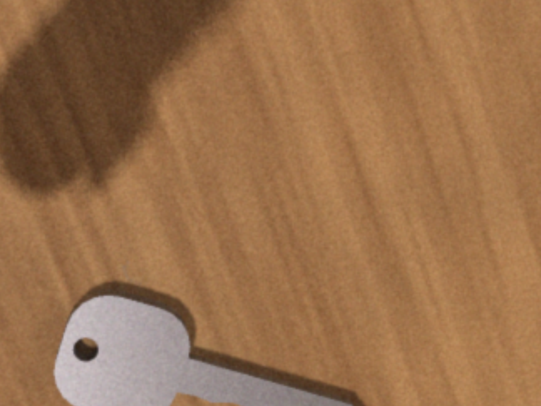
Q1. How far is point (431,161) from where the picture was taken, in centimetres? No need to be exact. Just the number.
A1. 19

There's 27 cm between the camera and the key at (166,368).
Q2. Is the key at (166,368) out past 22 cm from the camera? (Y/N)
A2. Y

